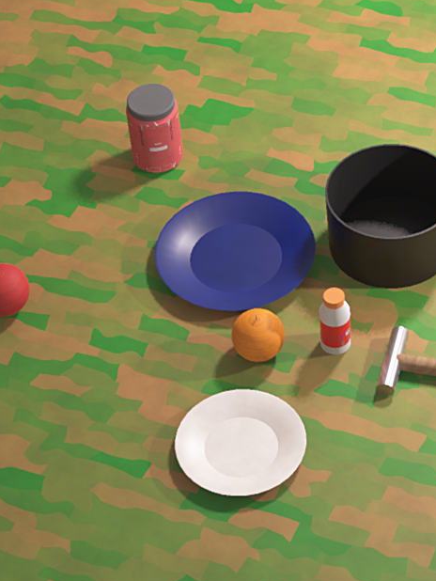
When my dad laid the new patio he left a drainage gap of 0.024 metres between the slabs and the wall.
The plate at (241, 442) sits 2.6 metres from the camera.
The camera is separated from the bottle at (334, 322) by 2.64 metres.
